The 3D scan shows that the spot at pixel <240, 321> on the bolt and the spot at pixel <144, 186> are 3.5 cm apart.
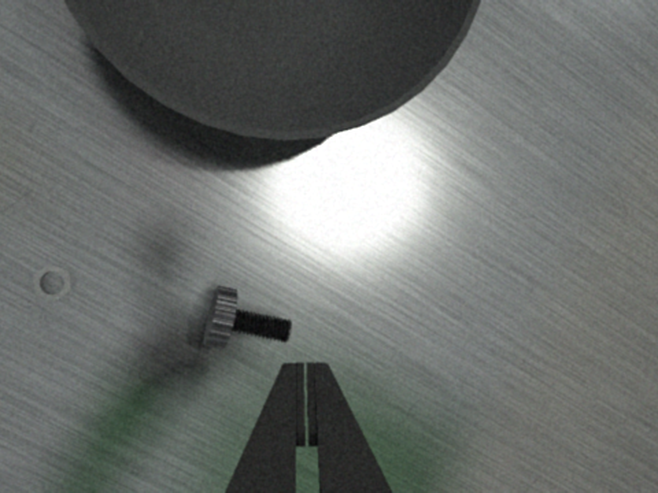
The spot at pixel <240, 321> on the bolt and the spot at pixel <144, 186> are 3.5 cm apart.
